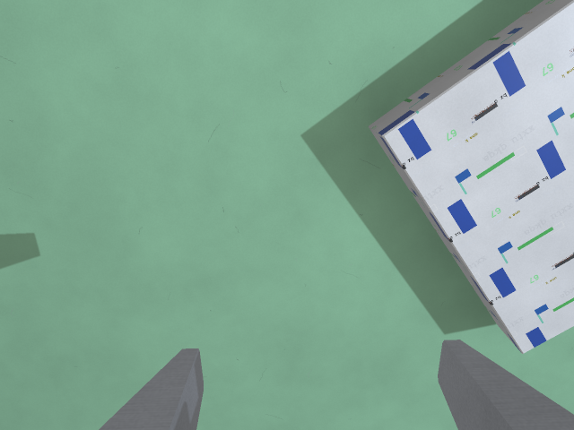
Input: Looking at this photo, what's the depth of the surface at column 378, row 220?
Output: 259mm from the camera.
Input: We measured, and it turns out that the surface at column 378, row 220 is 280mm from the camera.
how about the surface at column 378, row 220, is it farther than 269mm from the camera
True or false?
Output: True.
